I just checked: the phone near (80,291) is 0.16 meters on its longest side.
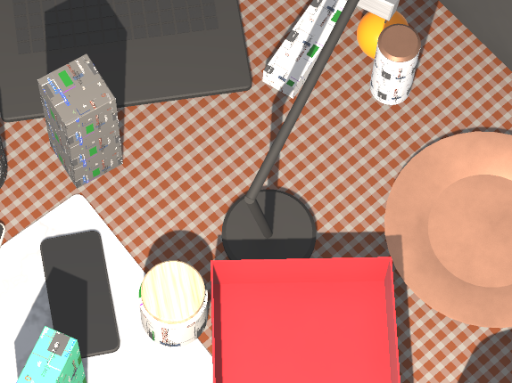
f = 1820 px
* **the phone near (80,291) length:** 0.16 meters
